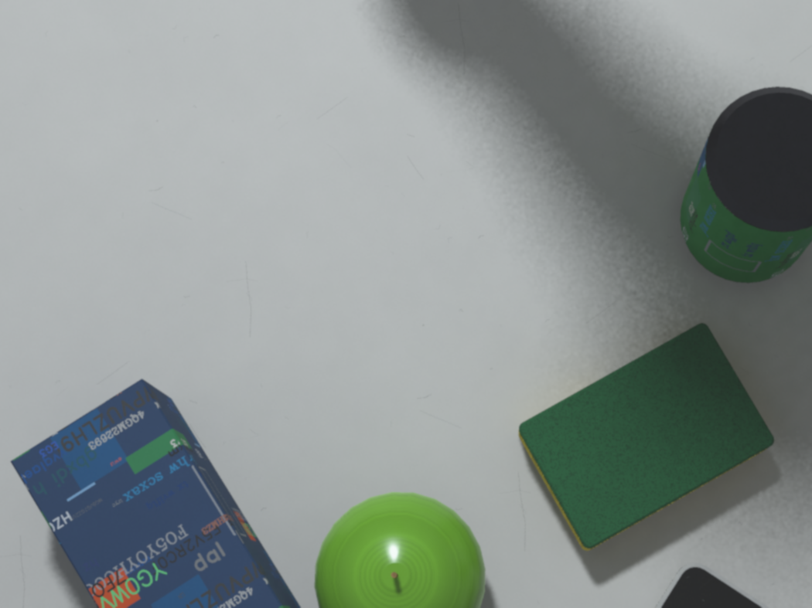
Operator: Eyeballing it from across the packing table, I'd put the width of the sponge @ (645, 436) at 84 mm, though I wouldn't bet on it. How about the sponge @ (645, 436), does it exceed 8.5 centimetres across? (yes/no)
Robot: No
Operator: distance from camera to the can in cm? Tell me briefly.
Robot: It's roughly 74.6 centimetres from the lens.
